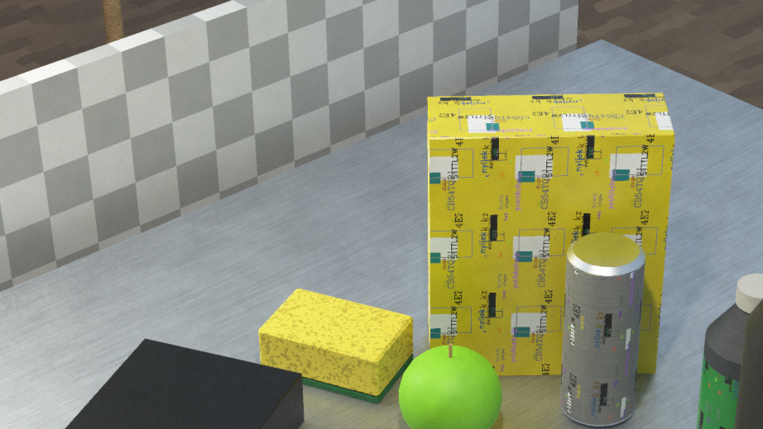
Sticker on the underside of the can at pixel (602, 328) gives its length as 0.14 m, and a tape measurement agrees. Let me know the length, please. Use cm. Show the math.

Actual size ≈ 14.0 cm, as given
Answer: 14.0 cm
